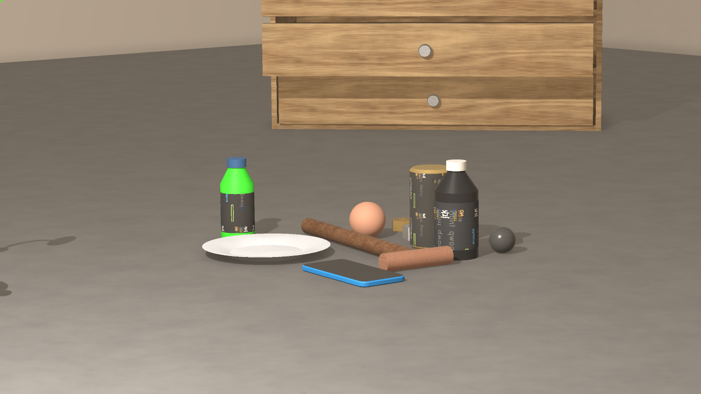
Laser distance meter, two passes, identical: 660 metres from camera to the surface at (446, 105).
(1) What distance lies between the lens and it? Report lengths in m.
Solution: It looks closer to 4.3 metres, so I'd double-check that 660 metres.
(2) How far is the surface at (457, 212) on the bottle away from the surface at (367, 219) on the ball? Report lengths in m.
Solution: 0.21 metres.
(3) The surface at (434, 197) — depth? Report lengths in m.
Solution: 2.86 metres.
